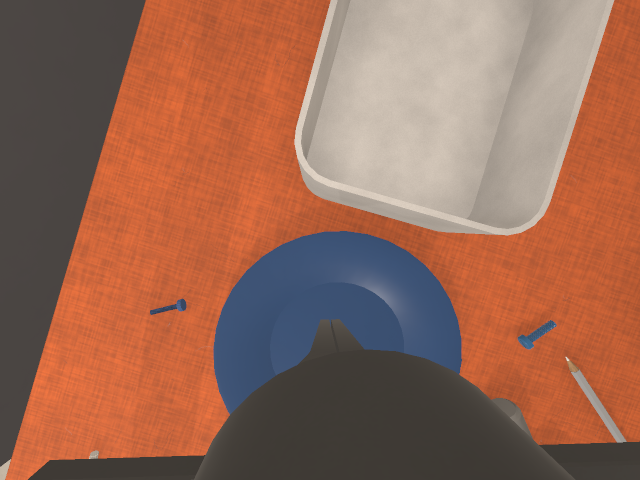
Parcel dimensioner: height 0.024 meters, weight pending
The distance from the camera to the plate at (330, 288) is 0.23 meters.
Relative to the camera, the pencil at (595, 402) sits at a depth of 0.23 meters.
